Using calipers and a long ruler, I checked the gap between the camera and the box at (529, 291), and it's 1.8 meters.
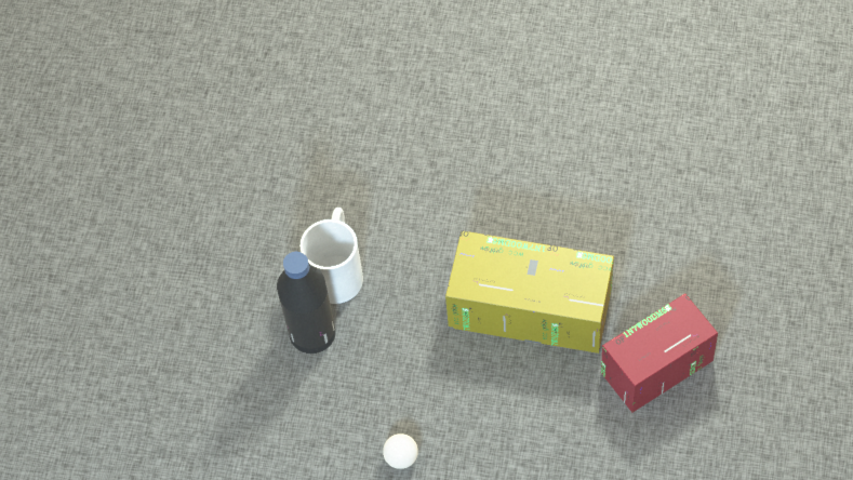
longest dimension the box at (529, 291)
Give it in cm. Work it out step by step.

Distance from the camera ≈ 180.0 cm, as given
Edges: (450, 278), (608, 305)
Apparent size = √((608 - 450)² + (305 - 278)²) = 160 px
Focal length ≈ 1970 px
Actual size = distance from the camera · apparent size / focal length = 180.0 · 160 / 1970 = 14.6 cm
